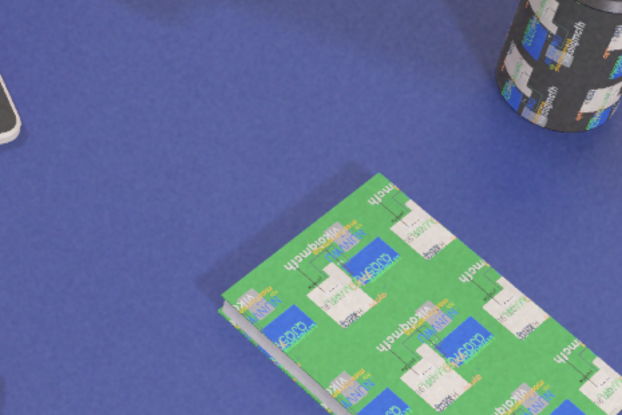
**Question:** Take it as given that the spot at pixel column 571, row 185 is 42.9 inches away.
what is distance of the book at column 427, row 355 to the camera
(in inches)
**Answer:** 38.8 inches.

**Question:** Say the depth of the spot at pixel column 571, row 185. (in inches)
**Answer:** 42.9 inches.

